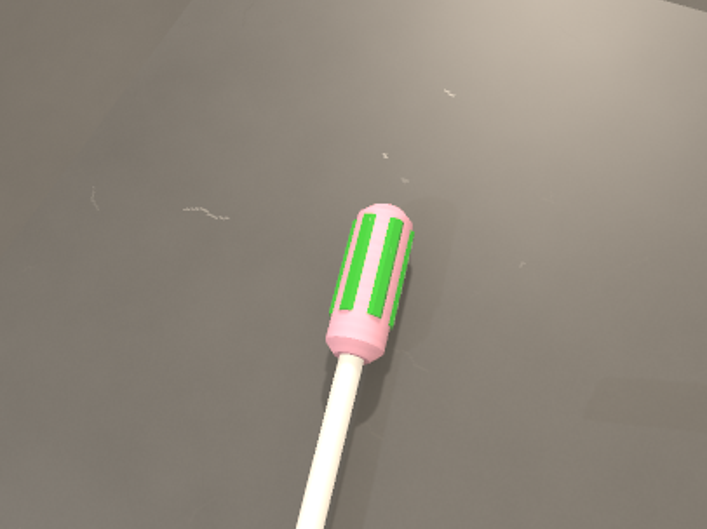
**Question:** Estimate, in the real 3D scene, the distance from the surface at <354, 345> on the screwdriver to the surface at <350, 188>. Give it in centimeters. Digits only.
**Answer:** 5.5

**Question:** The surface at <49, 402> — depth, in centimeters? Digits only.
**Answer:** 21.6

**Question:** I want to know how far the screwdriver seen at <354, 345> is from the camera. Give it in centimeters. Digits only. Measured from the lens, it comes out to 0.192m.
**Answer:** 19.2

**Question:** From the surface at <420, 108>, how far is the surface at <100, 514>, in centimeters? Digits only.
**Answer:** 14.4

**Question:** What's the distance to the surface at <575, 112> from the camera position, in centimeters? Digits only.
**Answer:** 22.4

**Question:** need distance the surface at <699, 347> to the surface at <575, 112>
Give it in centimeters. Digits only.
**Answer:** 7.5

